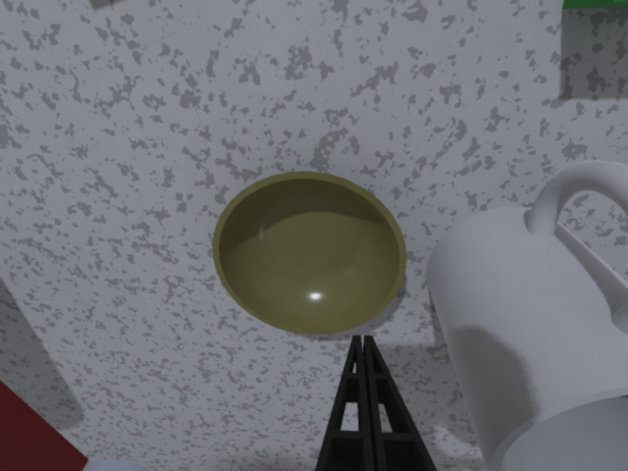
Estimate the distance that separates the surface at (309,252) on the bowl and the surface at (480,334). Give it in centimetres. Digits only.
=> 8.9
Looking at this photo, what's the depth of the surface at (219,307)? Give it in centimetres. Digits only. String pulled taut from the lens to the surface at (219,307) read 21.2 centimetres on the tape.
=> 21.2
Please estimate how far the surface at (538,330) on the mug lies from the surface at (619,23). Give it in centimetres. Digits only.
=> 11.6
